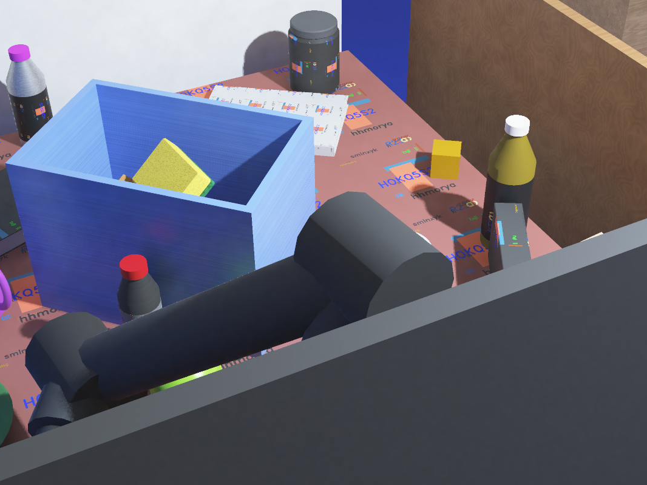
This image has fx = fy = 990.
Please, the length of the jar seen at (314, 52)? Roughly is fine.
13 centimetres
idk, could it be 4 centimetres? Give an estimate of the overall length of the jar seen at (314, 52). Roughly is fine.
13 centimetres
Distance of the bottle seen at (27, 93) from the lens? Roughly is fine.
147 centimetres
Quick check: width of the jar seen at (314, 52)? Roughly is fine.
8 centimetres
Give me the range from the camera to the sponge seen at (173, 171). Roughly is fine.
115 centimetres
